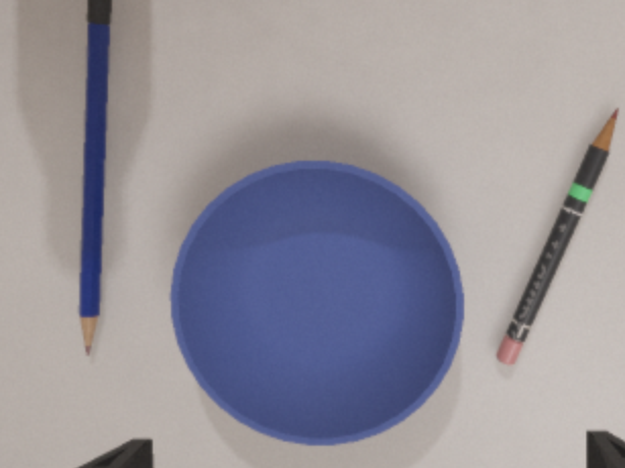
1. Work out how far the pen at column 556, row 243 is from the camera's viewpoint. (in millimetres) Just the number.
297
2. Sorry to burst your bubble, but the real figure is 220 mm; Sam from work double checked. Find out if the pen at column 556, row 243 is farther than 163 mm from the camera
Yep.
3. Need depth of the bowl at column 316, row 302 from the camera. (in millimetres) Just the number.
237
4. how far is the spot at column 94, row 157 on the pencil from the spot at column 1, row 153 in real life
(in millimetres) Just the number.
31
